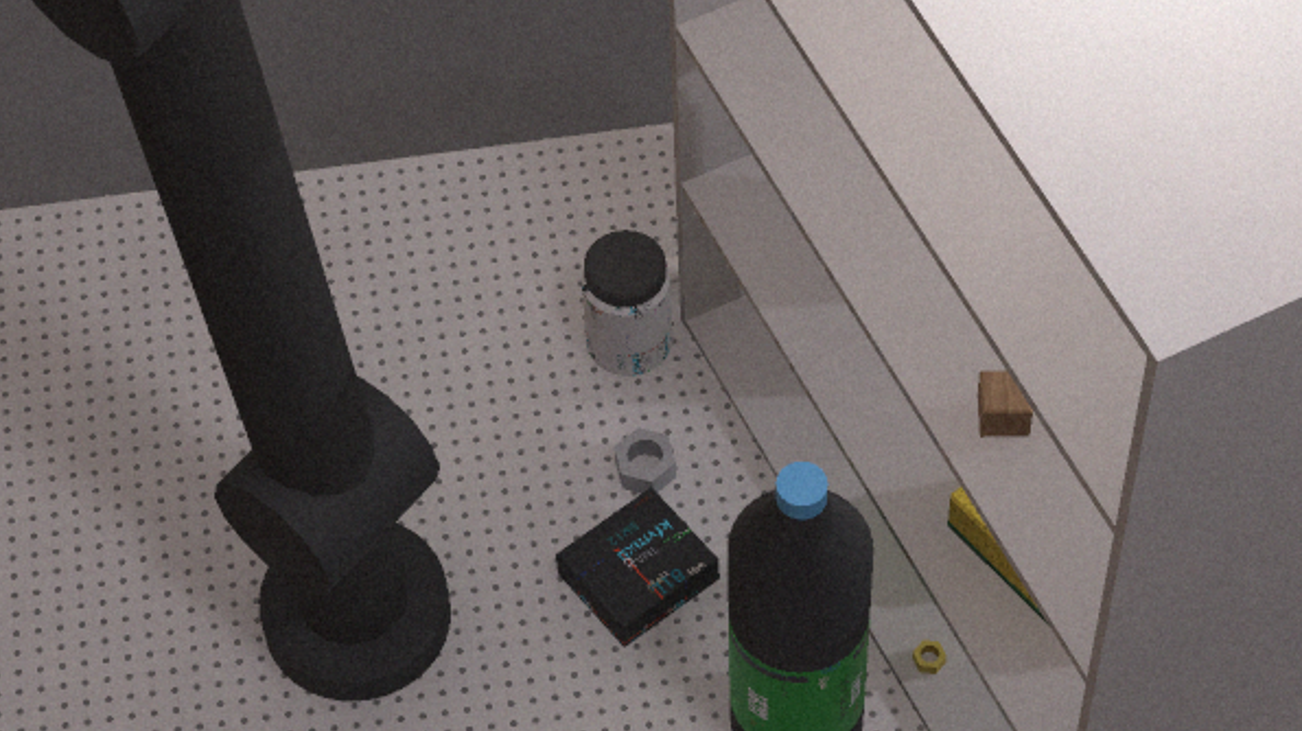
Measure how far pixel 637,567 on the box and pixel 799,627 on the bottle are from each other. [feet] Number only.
0.8

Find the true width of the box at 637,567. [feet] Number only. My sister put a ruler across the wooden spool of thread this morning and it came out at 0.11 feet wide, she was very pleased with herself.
0.3

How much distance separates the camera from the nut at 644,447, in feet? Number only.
7.5

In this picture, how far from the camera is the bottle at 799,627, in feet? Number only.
6.5

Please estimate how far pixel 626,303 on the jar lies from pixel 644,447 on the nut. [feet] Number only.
0.4

